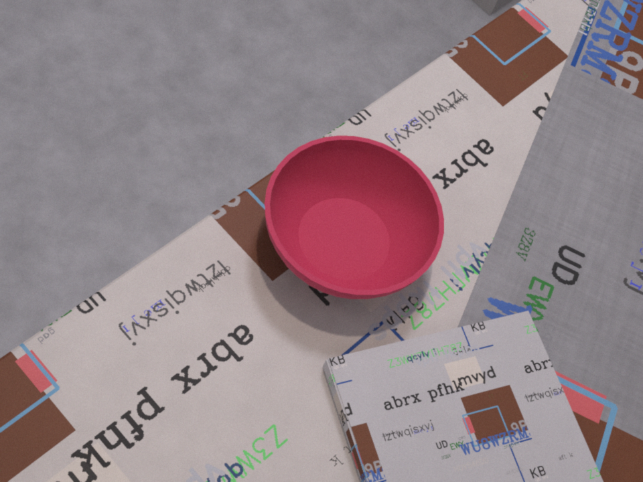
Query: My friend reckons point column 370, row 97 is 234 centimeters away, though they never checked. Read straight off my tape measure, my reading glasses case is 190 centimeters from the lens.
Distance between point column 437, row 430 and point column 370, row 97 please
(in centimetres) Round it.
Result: 130 centimeters
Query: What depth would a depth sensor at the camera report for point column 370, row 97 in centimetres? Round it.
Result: 175 centimeters
